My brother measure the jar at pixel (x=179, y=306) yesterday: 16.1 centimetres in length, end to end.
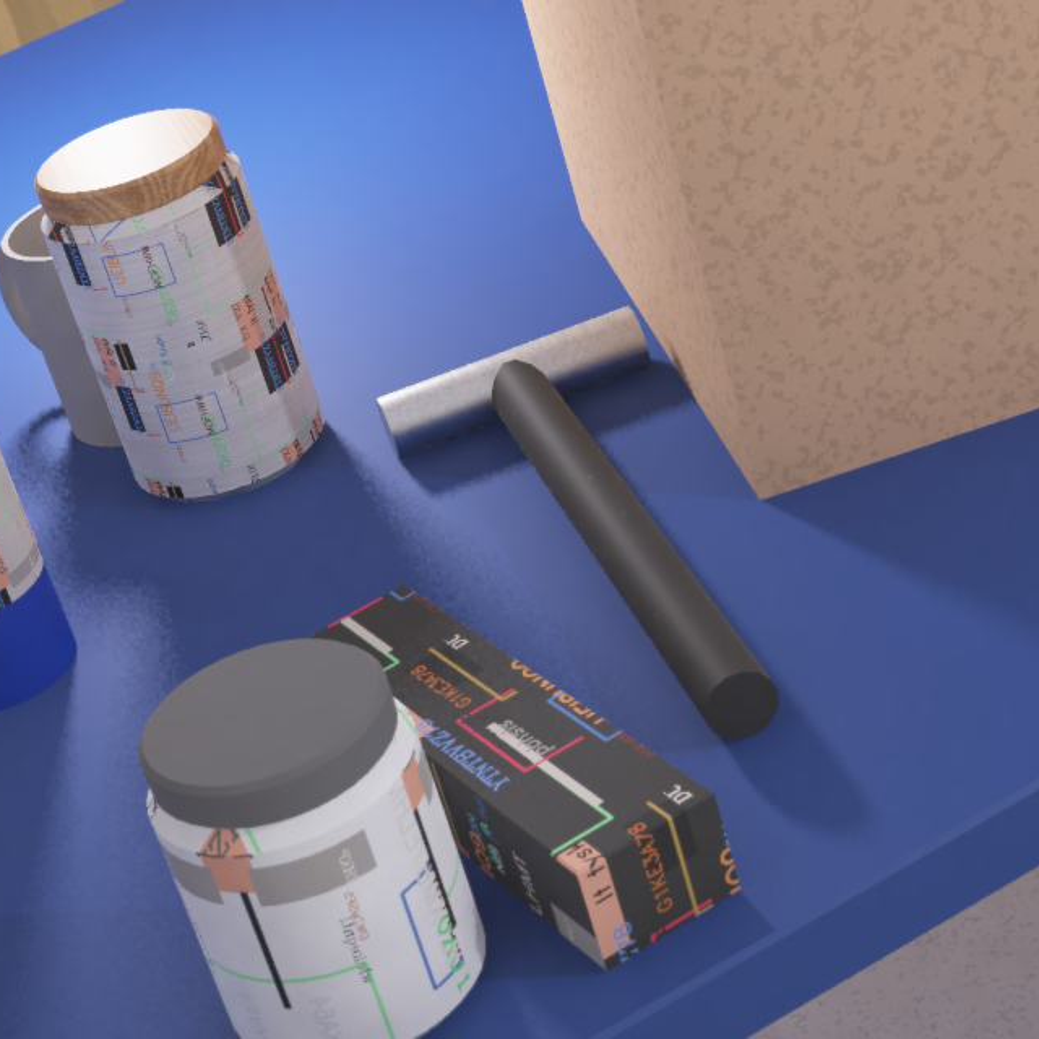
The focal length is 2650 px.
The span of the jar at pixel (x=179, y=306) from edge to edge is 8.3 centimetres.
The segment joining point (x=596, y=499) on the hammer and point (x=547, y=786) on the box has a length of 18.9 centimetres.
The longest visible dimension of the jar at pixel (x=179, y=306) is 16.1 centimetres.
